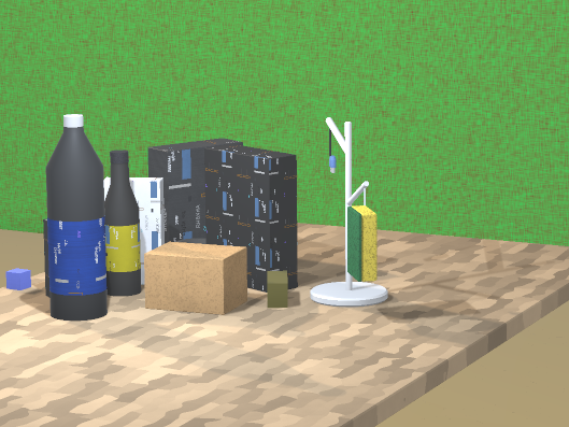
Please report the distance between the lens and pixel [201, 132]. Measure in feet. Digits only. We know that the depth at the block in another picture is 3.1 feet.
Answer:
22.9
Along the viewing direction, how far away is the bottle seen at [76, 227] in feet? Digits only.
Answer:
10.4
